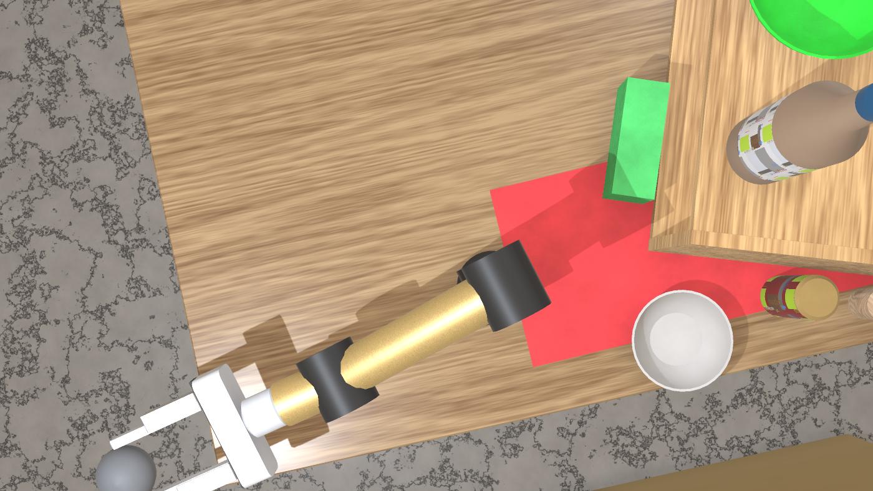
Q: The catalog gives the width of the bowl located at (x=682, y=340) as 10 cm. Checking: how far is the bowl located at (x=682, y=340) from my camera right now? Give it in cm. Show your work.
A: Actual span = 10.0 cm (from the question)
Endpoints: (637, 318), (727, 363)
Apparent span = √((727 − 637)² + (363 − 318)²) = 101 px
Focal length ≈ 1030 px
Depth = focal length × actual span ÷ apparent span = 1030 × 10.0 ÷ 101 = 102.0 cm
